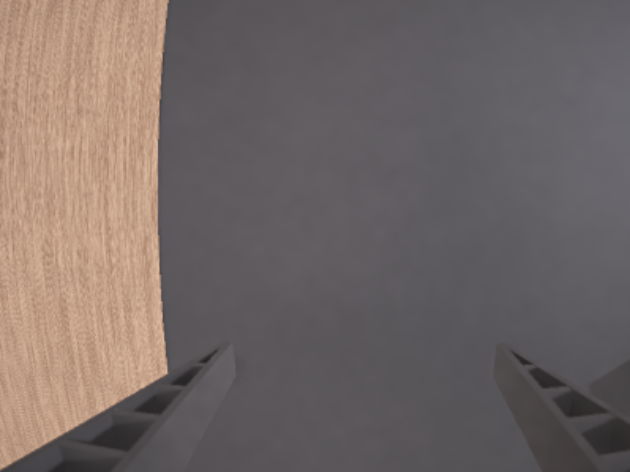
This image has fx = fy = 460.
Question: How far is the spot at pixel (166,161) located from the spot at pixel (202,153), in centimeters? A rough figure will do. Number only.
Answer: 2

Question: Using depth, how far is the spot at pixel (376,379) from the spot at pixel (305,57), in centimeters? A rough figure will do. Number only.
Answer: 16

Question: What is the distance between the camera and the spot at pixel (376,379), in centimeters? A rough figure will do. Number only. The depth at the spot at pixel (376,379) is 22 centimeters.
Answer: 22

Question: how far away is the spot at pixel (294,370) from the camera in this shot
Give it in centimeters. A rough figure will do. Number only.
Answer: 22

